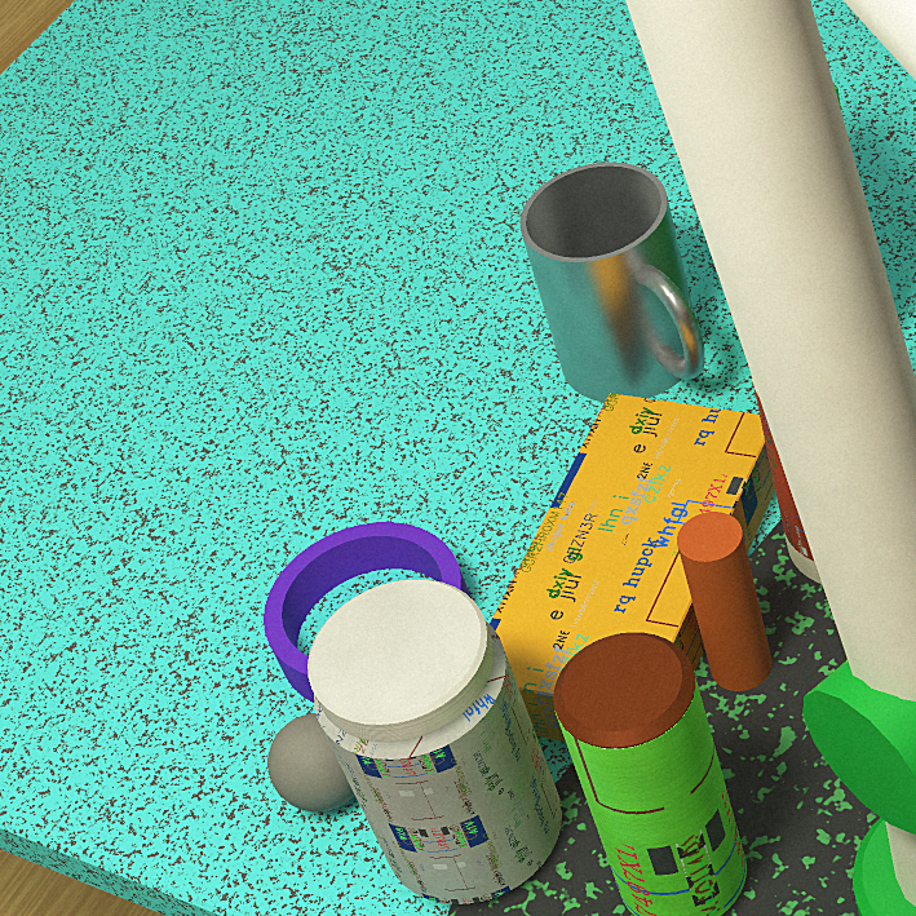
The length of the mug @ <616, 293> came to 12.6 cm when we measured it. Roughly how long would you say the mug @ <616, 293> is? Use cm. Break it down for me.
Physical size = 12.6 cm (your figure)
There's nothing to calculate: the length is 12.6 cm.
